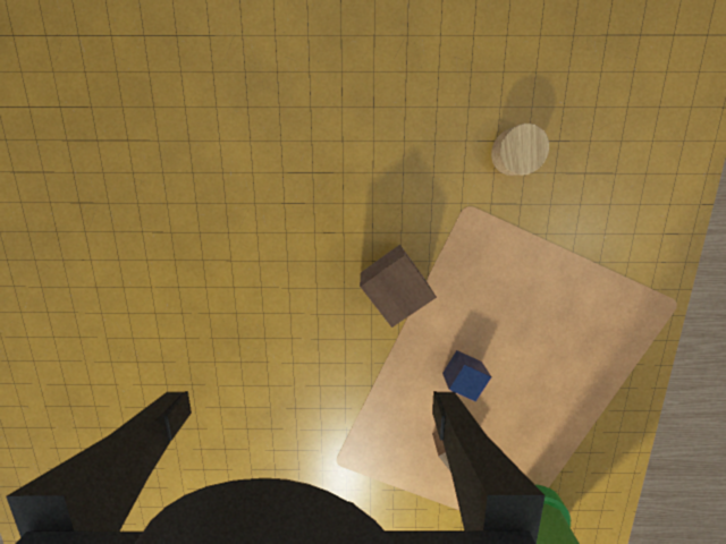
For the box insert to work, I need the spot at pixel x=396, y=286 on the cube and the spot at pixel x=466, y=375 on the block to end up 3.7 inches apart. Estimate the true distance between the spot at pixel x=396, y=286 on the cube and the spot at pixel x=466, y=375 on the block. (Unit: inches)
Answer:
5
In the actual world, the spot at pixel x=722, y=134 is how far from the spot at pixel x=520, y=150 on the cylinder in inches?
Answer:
7.9
